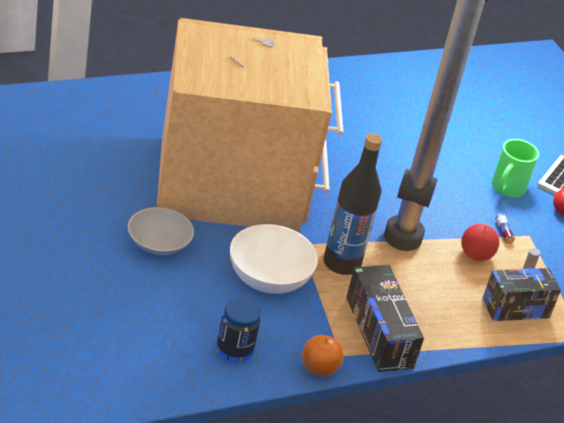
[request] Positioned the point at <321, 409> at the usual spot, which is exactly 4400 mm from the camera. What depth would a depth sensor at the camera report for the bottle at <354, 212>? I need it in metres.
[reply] approx. 3.21 m
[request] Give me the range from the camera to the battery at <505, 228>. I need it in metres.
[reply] approx. 3.53 m
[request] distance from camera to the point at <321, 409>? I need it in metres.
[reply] 4.4 m
